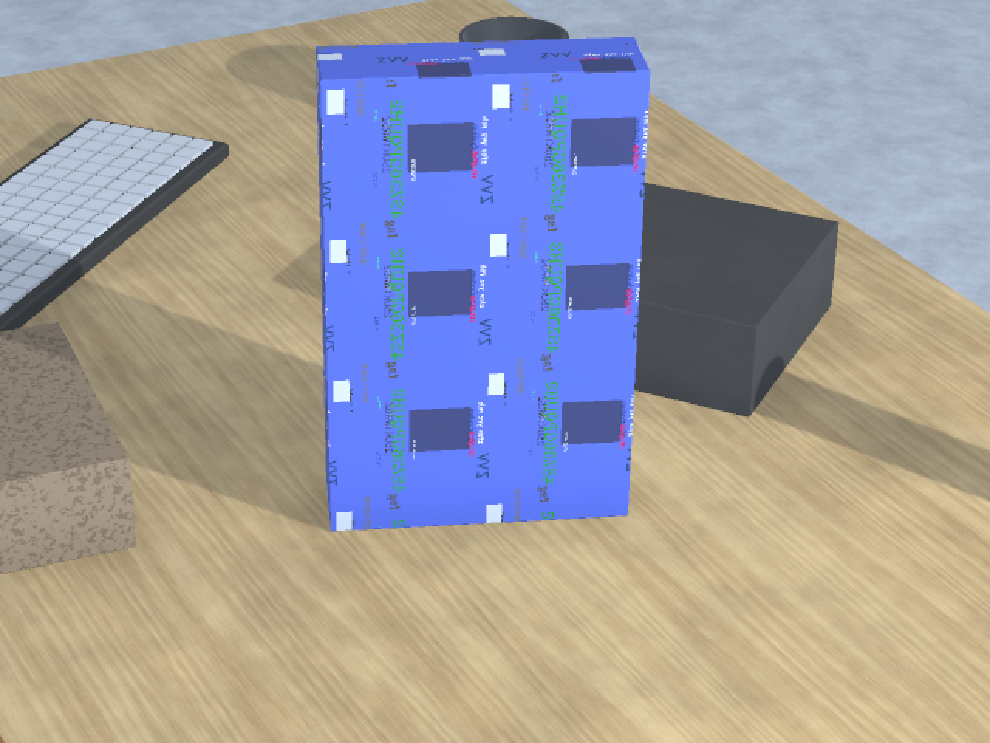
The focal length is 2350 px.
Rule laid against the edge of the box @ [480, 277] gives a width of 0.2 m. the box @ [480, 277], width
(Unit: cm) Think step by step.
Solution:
True span ≈ 20.0 cm (as stated)
No estimate is needed, so the answer is 20.0 cm.
